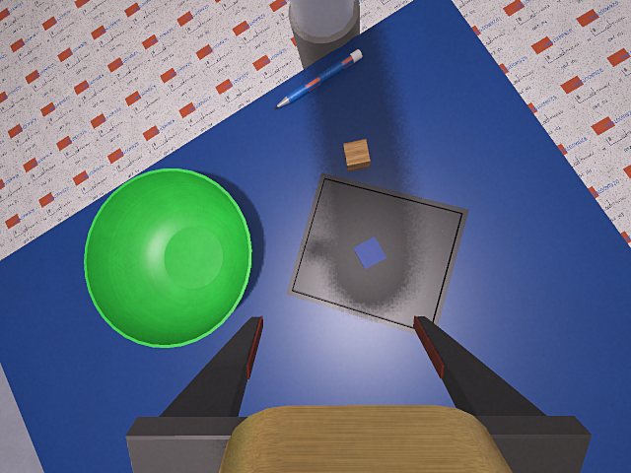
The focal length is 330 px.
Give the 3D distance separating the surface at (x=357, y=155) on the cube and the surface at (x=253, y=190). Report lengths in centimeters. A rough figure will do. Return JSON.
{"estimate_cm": 14}

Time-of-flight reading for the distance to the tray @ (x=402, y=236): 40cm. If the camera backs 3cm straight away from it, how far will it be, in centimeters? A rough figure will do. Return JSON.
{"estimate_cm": 43}

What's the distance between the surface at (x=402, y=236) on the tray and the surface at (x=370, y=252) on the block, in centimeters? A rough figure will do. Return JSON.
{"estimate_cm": 5}

